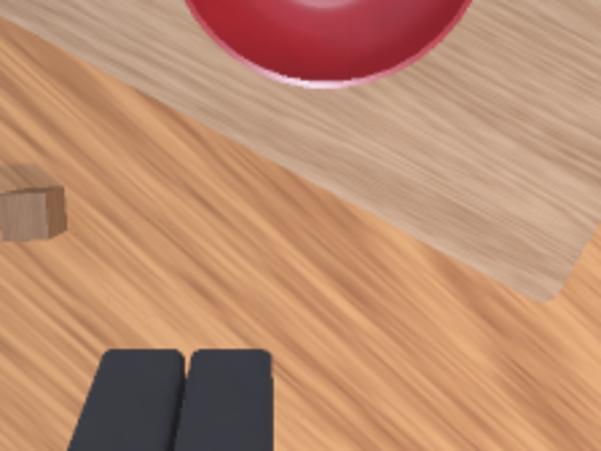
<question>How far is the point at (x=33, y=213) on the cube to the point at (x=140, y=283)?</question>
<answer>2.8in</answer>
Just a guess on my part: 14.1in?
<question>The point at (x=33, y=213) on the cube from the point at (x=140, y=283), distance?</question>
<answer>2.8in</answer>
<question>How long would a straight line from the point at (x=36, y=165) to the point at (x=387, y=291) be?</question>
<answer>8.2in</answer>
